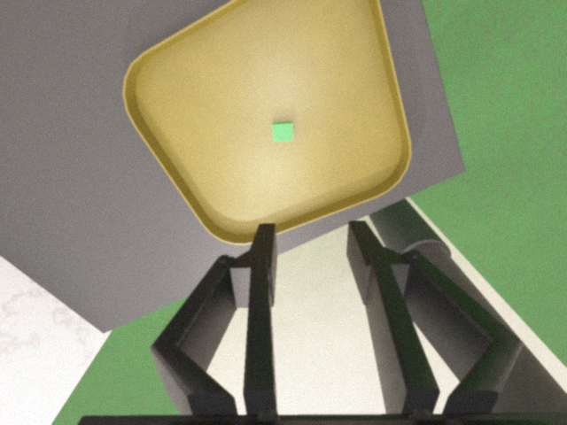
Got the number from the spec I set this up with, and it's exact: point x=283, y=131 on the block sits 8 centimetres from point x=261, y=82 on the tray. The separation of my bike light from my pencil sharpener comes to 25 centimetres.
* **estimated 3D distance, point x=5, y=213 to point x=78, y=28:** 40 centimetres
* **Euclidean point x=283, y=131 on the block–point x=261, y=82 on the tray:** 8 centimetres
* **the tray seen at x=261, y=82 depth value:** 42 centimetres
